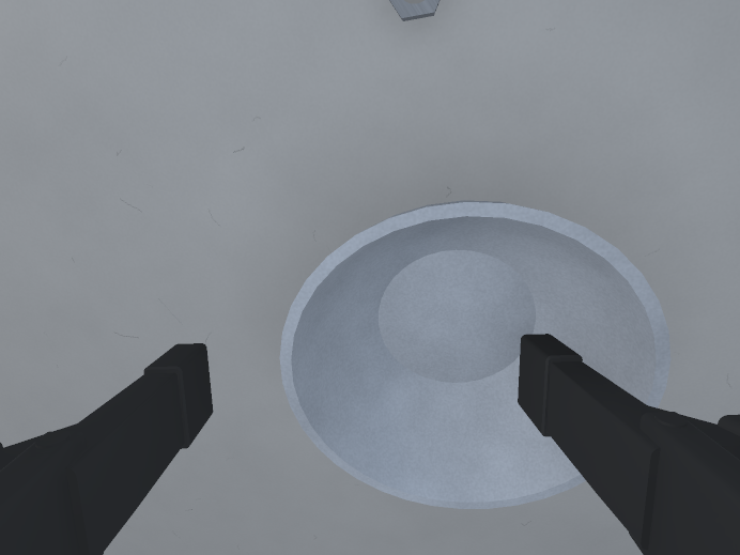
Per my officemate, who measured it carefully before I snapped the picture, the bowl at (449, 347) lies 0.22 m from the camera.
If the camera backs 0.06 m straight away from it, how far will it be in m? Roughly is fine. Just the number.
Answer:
0.28
